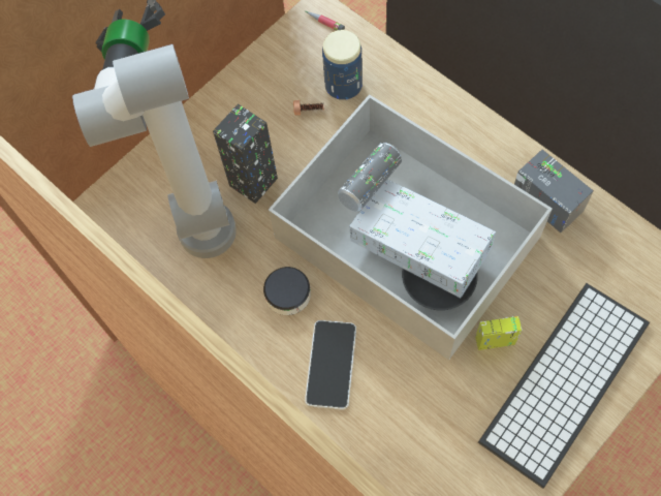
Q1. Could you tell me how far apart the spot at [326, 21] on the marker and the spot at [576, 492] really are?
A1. approximately 1.41 meters

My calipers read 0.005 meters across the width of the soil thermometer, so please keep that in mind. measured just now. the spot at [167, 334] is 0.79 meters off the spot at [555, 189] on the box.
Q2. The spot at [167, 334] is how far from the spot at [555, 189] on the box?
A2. 0.79 meters

